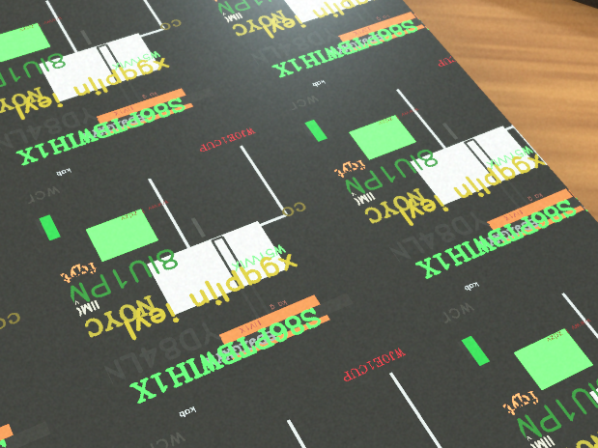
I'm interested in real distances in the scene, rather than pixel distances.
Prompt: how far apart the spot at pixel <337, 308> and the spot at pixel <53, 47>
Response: 9.5 cm

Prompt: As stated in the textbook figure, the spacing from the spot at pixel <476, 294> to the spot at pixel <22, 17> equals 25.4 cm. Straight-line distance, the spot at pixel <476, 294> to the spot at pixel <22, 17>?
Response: 25.4 cm

